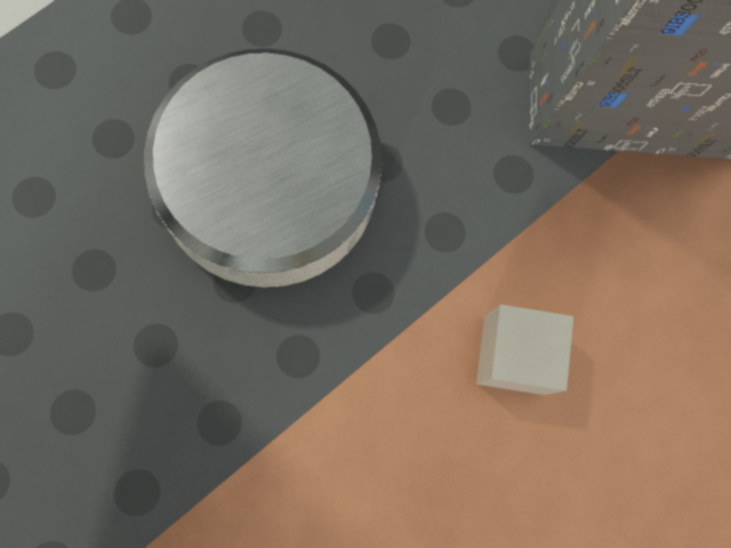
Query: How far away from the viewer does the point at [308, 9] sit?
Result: 0.329 m
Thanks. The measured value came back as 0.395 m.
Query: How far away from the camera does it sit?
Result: 0.395 m
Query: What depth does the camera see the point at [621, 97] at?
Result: 0.331 m
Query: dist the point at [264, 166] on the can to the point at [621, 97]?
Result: 0.153 m
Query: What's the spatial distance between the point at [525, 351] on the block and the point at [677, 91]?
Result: 0.124 m
